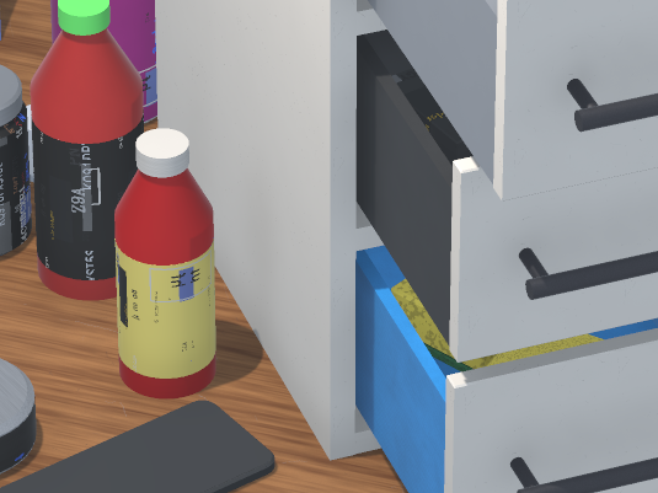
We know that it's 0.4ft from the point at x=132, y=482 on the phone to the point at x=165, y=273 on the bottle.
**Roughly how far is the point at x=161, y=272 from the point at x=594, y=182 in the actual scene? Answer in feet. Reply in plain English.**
A string stretched from the point at x=161, y=272 to the point at x=594, y=182 would measure 1.1ft.

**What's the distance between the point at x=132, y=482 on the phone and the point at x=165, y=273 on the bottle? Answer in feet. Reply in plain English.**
The vector from the point at x=132, y=482 on the phone to the point at x=165, y=273 on the bottle has a length of 0.4ft.

